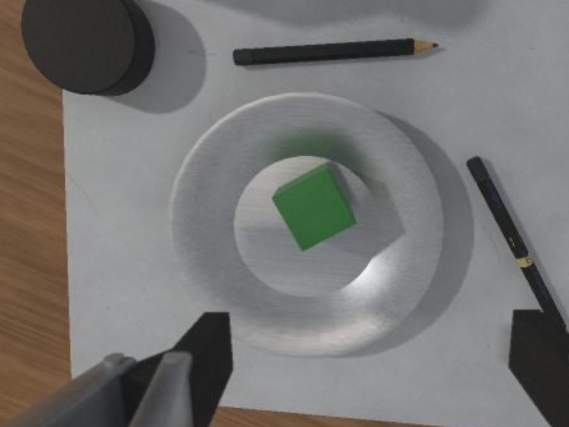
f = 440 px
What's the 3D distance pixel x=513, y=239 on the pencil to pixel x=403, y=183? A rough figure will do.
7 cm
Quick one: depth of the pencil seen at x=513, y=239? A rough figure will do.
23 cm
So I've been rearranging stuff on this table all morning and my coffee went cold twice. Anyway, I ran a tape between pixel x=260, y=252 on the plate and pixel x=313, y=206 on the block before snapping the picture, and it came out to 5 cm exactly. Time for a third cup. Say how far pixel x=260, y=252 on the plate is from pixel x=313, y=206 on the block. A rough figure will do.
5 cm
